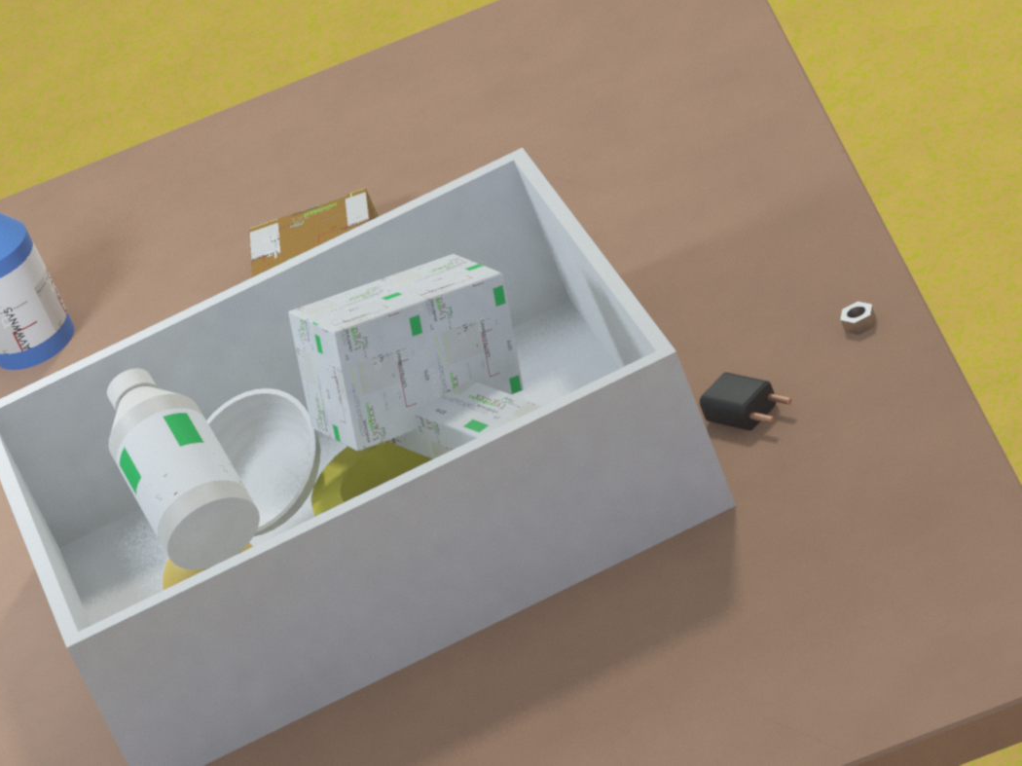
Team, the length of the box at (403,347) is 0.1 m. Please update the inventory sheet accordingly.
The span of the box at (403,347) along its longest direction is 0.1 m.
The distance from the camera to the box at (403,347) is 1.75 m.
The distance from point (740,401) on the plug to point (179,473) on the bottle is 0.26 m.
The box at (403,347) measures 0.06 m across.
